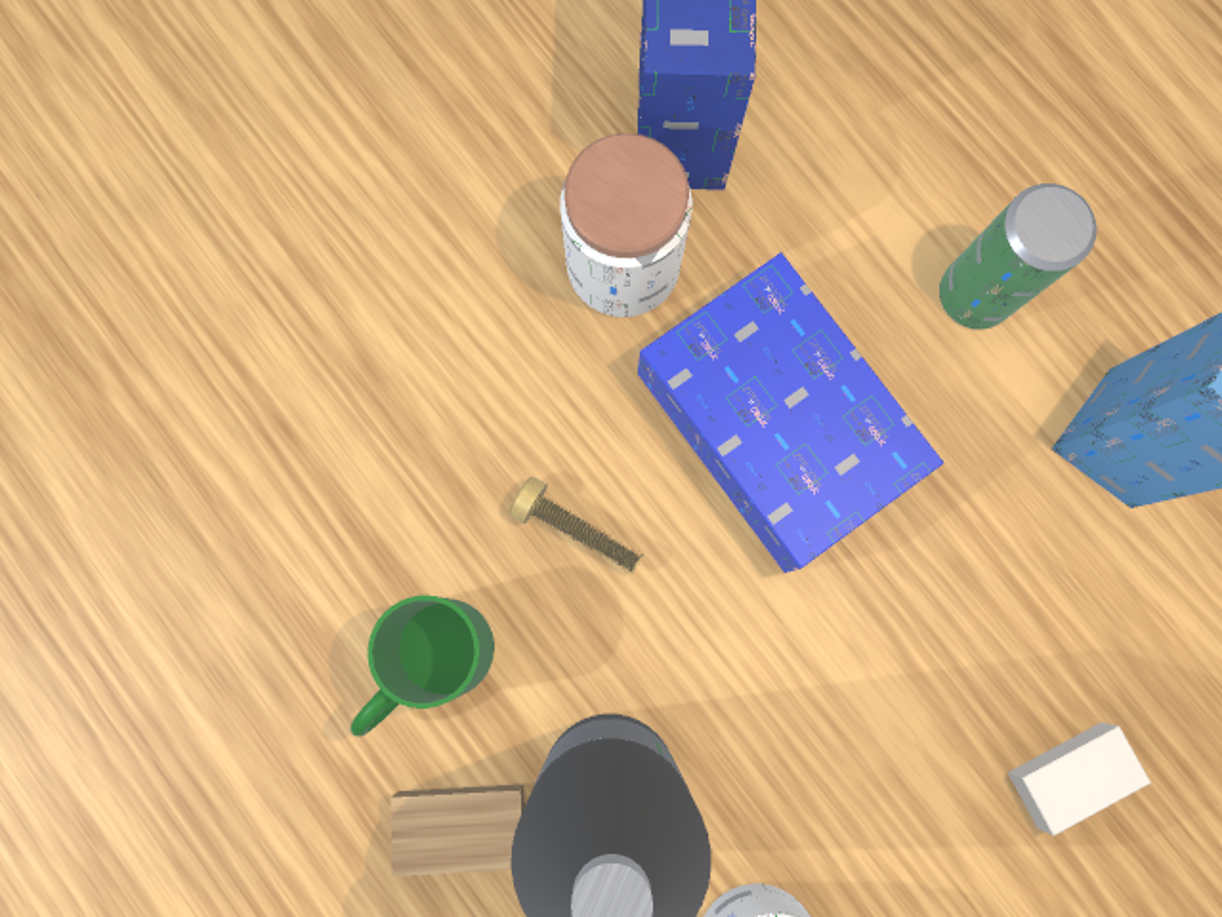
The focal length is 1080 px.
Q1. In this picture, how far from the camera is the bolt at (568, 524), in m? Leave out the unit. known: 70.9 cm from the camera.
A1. 0.709

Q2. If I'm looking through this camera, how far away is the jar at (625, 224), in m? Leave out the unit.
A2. 0.625

